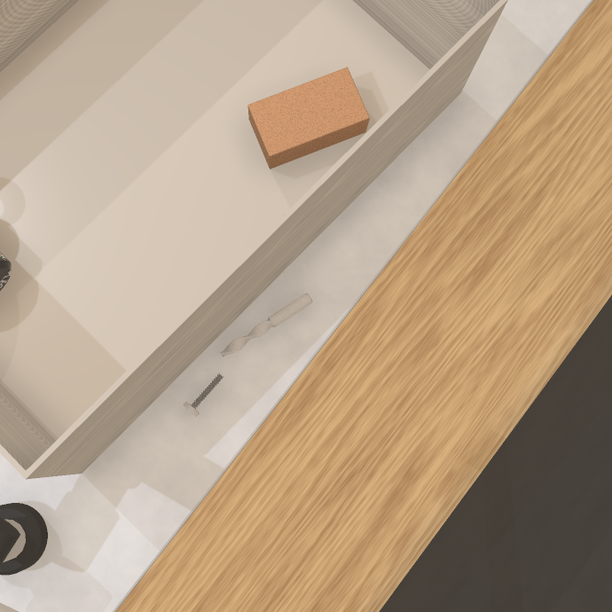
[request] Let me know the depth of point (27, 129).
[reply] Seen from the camera, point (27, 129) lies at a depth of 102cm.
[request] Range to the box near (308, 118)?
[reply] The box near (308, 118) sits 98.4cm from the camera.
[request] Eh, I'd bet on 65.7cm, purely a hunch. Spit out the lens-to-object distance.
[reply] The box near (308, 118) has a depth from the camera of 98.4cm.
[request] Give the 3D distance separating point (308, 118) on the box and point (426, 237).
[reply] Between point (308, 118) on the box and point (426, 237), the distance is 84.9cm.
